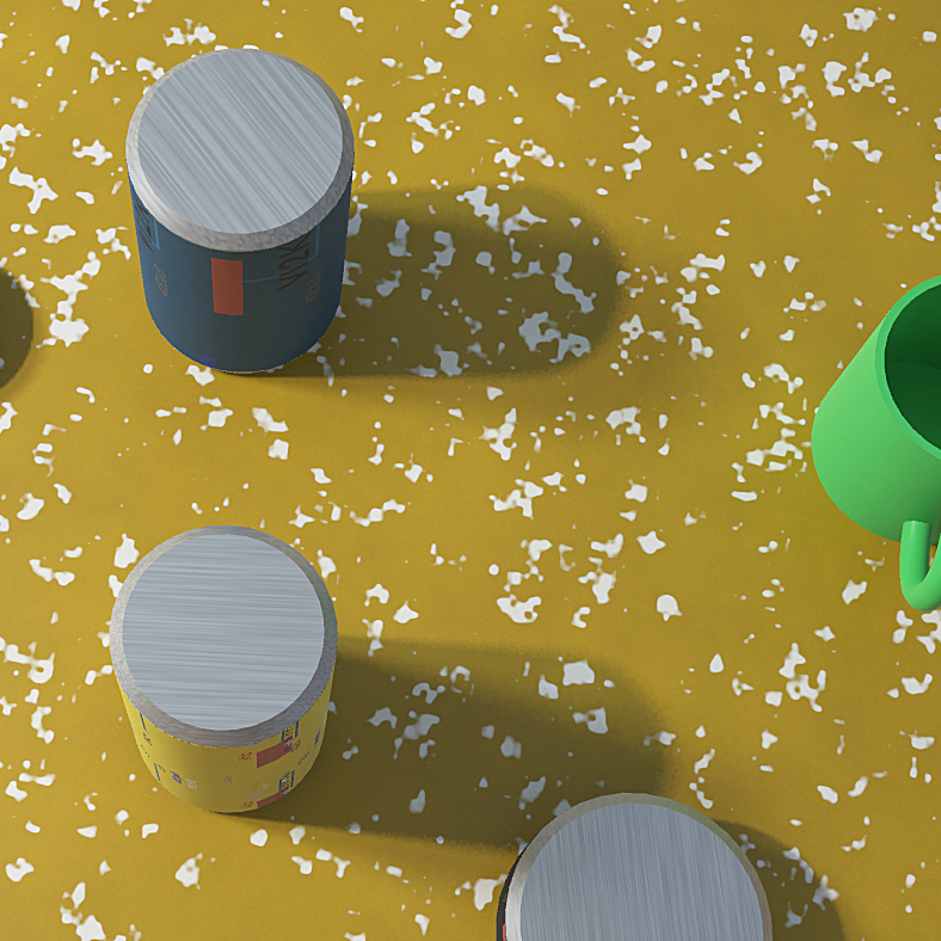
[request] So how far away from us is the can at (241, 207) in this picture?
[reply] Roughly 60.1 centimeters.
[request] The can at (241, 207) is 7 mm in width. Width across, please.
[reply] Roughly 7 centimeters. The 7 mm figure must have the wrong number or unit.
